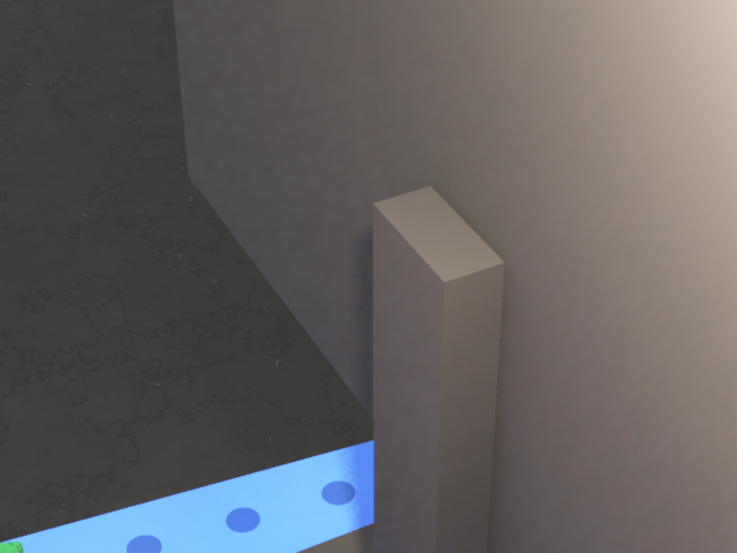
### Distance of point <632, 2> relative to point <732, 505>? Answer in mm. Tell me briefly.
Approximately 154 millimetres.

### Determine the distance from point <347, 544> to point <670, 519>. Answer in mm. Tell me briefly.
Approximately 332 millimetres.

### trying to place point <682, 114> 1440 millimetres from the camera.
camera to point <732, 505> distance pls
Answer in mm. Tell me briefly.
Around 481 millimetres.

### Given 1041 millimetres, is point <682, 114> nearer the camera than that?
Yes

